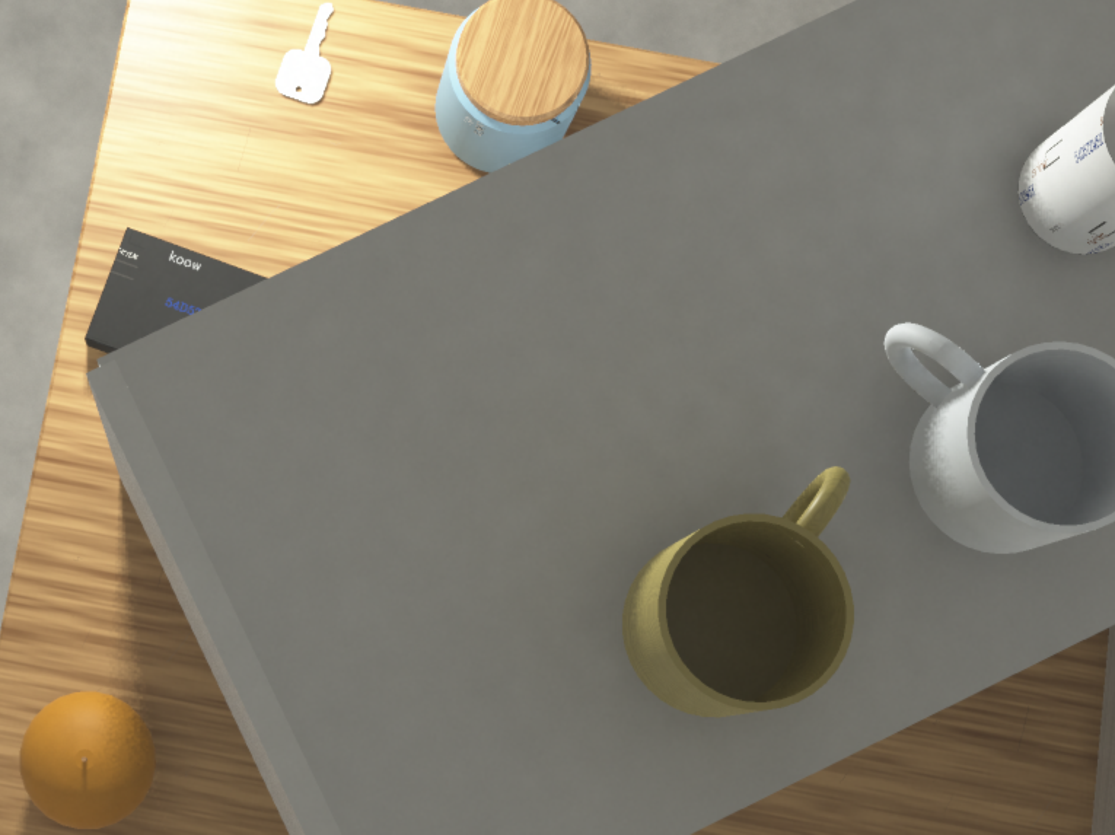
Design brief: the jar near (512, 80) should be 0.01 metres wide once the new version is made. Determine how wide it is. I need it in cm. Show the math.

Distance ~ 158.0 cm
Edge pixels: (449, 51), (573, 113)
Size in pixels = sqrt((573 - 449)**2 + (113 - 51)**2) = 139 px
Focal length ~ 2980 px
Actual size = distance * size in pixels / focal length = 158.0 * 139 / 2980 = 7.4 cm
